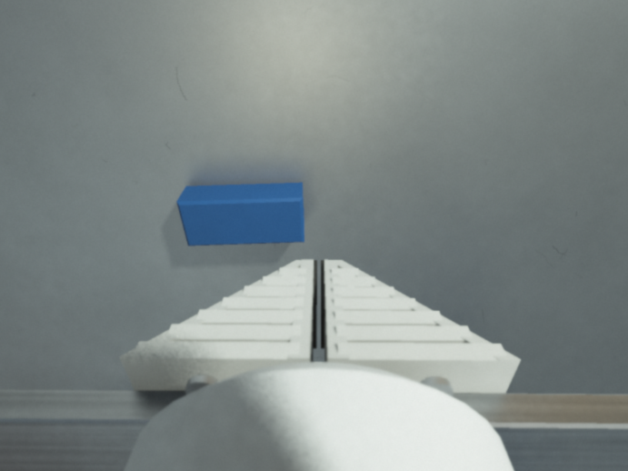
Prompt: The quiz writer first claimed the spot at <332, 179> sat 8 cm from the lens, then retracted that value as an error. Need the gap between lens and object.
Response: roughly 16.4 cm

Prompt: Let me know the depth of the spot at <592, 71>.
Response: roughly 14.2 cm

